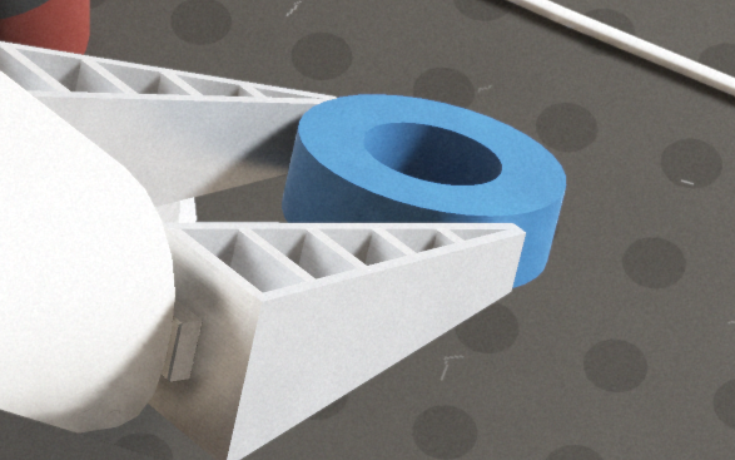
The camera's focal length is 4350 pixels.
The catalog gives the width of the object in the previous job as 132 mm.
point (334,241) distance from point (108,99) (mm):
66
